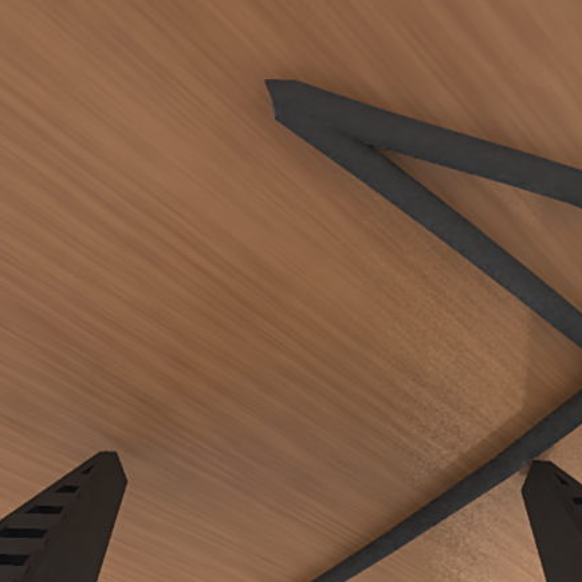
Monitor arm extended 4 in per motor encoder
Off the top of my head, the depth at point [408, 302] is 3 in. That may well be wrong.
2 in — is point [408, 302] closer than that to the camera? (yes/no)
No.
